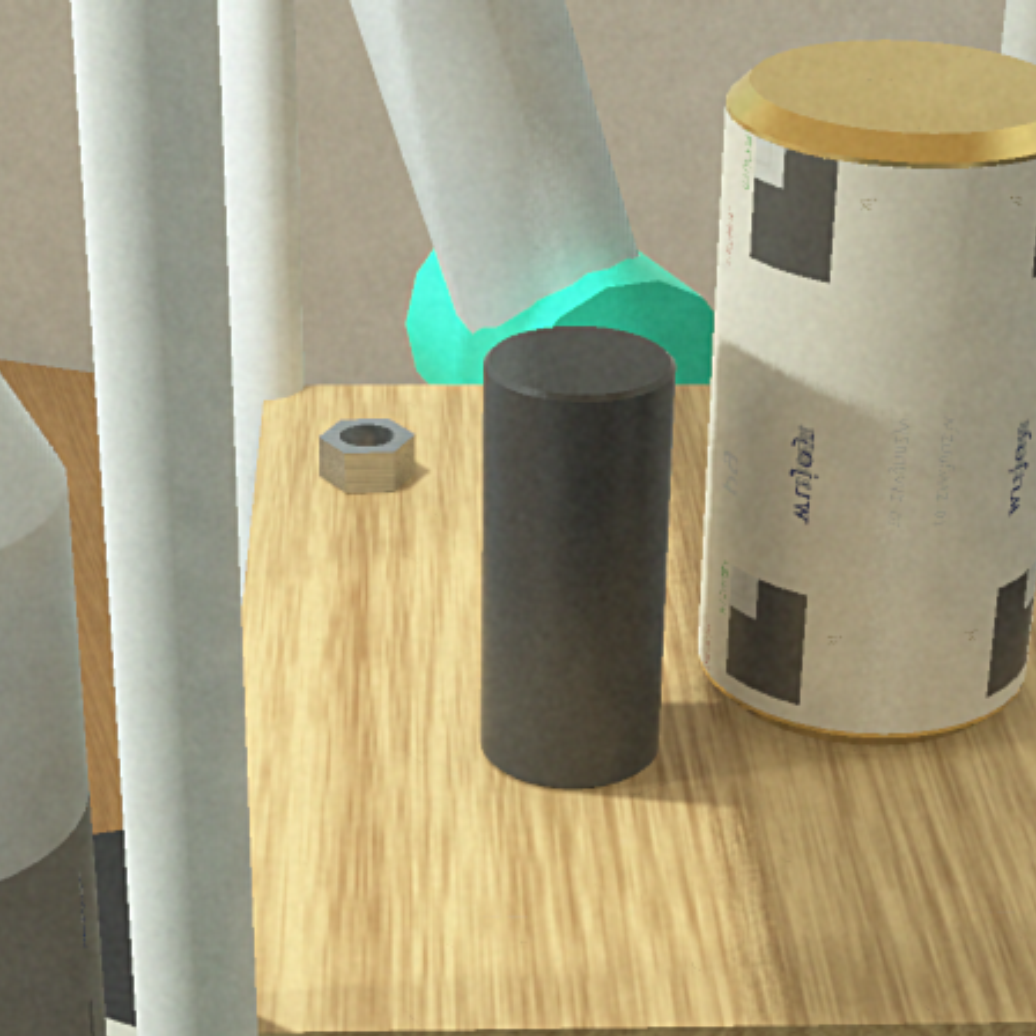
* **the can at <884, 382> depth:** 49.9 cm.
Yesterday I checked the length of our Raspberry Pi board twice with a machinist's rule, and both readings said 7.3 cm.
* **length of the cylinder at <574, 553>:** 8.5 cm.
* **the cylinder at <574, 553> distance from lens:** 49.8 cm.
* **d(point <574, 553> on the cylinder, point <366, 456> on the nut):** 14.4 cm.
